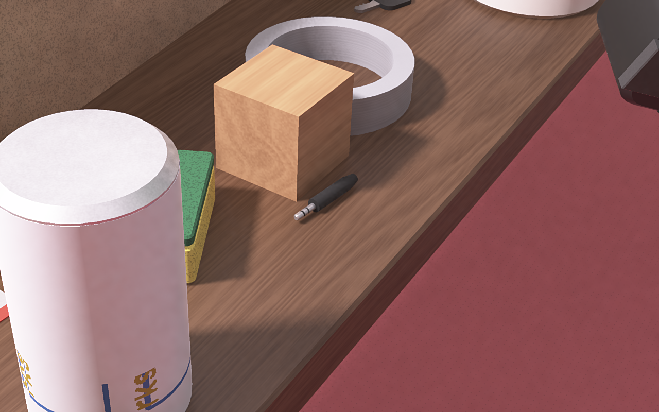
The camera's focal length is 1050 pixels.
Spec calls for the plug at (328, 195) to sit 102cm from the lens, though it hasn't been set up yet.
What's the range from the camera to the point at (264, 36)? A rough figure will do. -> 63cm
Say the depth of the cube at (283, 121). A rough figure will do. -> 52cm
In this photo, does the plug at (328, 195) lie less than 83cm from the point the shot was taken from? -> Yes
